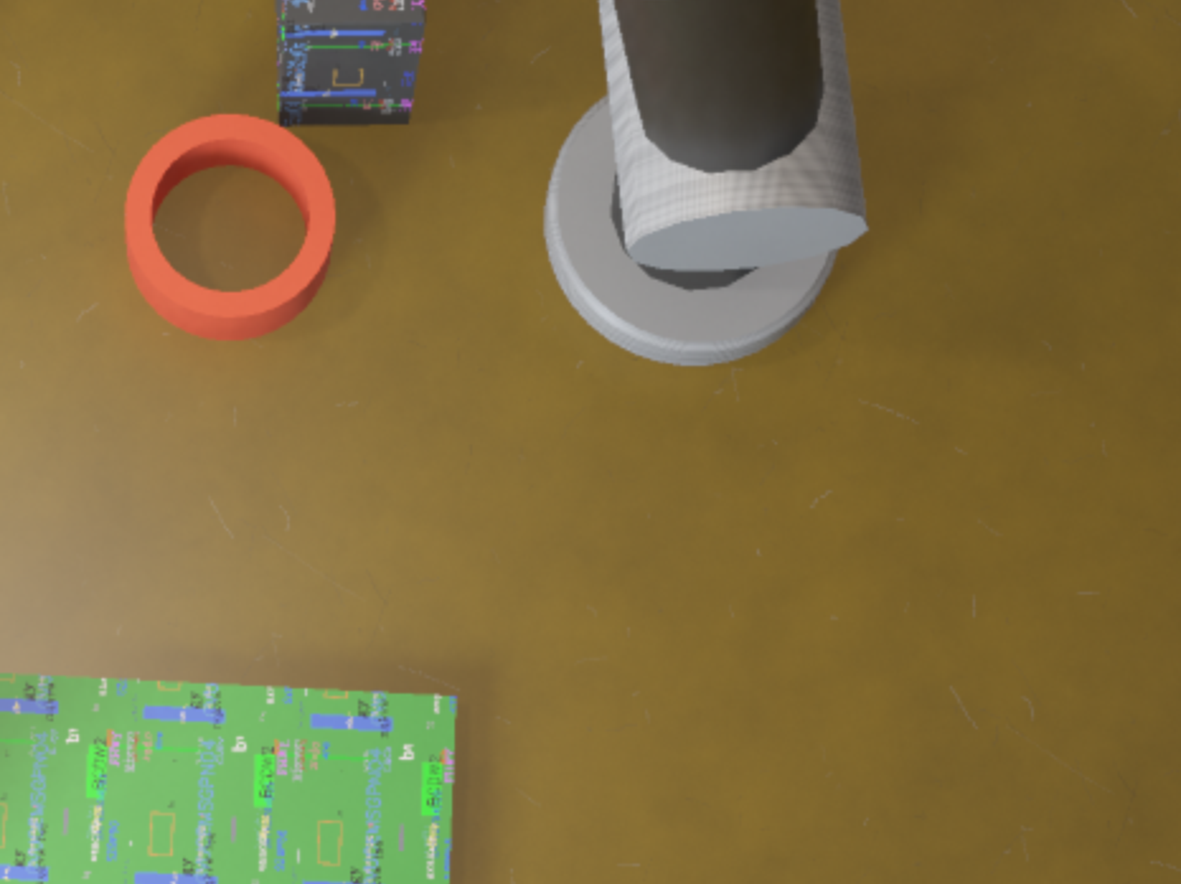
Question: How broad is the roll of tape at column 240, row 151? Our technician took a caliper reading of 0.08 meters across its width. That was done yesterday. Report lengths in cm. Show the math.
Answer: Physical span = 8.0 cm (your figure)
Answer: 8.0 cm
